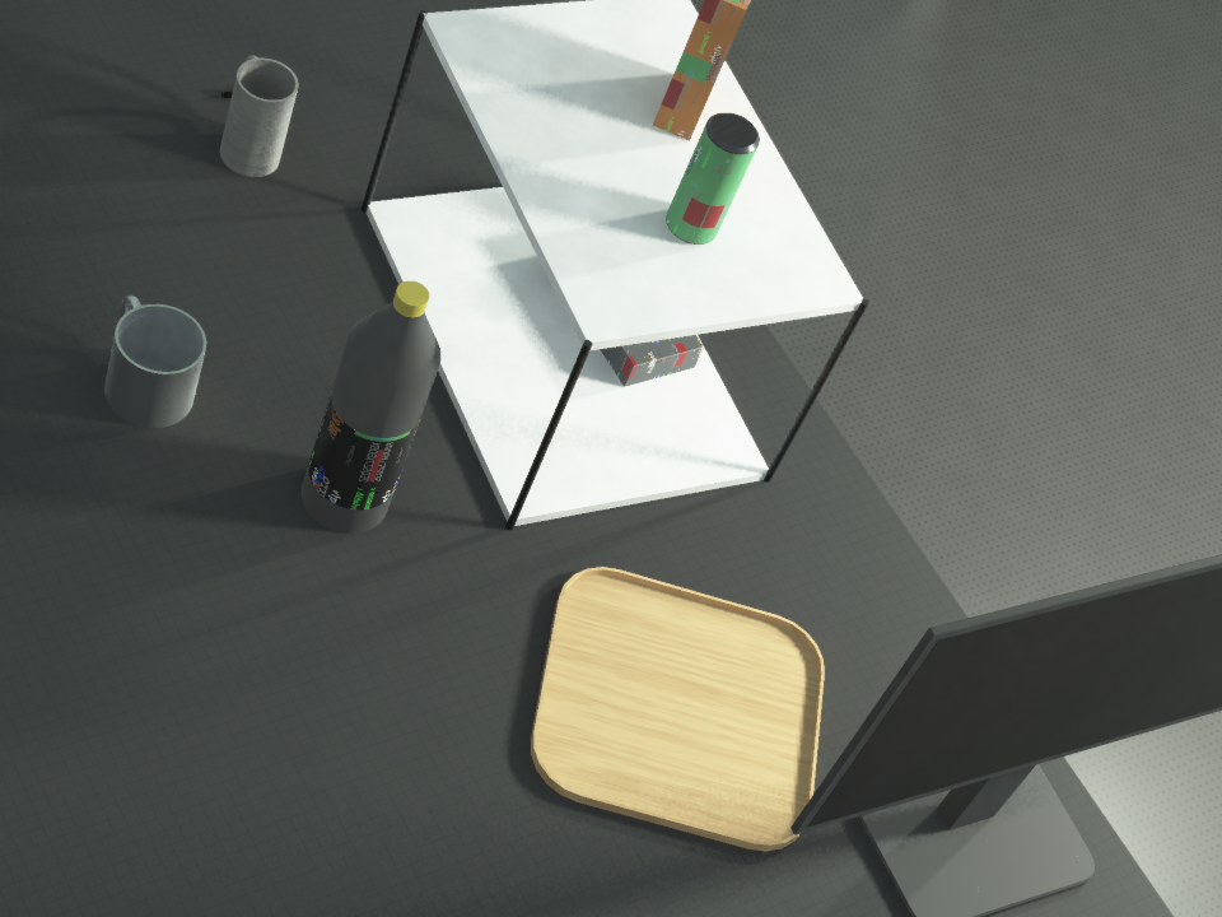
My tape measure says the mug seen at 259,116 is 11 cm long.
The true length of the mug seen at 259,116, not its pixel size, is 11 cm.
